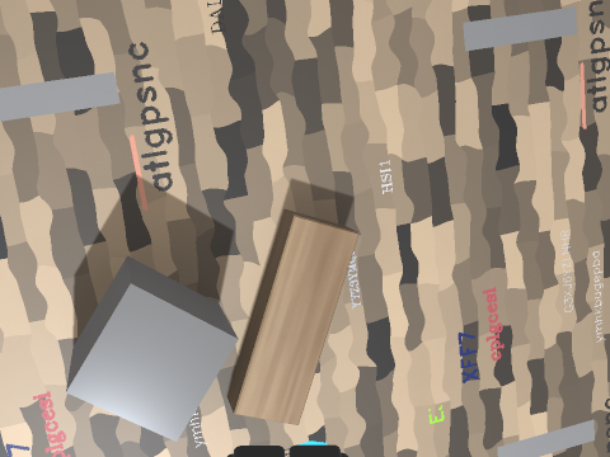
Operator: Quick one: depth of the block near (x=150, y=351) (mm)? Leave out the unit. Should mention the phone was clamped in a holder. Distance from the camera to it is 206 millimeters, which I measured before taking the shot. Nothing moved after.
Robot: 206
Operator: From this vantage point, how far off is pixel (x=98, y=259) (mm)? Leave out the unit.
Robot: 236
